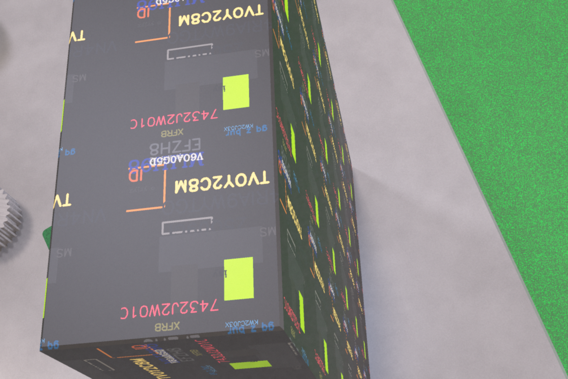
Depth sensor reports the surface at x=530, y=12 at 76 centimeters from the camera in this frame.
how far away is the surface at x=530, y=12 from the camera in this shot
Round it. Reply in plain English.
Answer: That's 76 centimeters.
